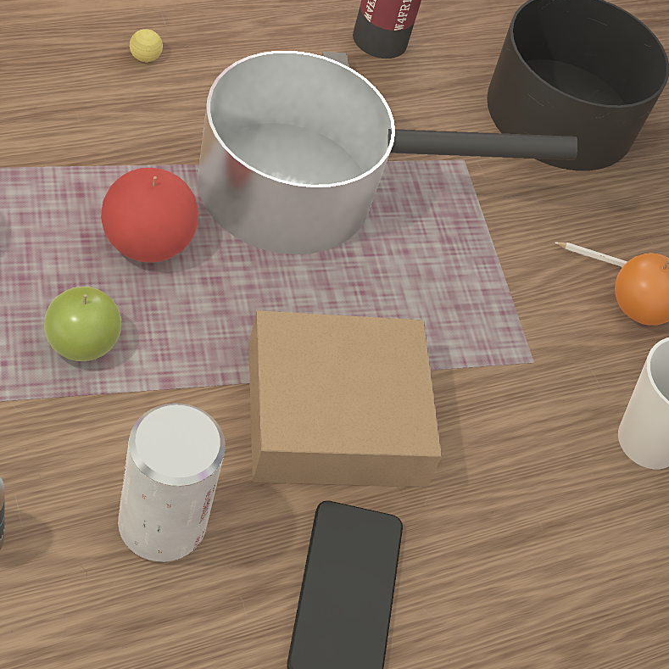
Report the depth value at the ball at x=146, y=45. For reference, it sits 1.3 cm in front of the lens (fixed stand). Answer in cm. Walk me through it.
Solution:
1.3 cm can't be right, so I'll go by the picture.
True size ≈ 3.1 cm
Endpoints: (130, 45), (162, 45)
Size in the image = 162 - 130 = 32 px
Focal length ≈ 1330 px
Distance = focal length * true size / size in the image = 1330 * 3.1 / 32 = 128.8 cm
